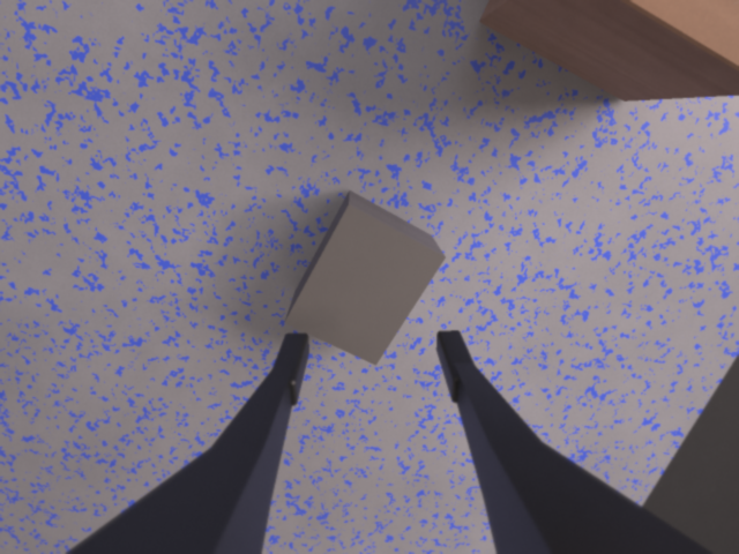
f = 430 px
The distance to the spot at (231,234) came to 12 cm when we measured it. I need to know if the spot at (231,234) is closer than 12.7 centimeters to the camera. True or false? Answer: True.
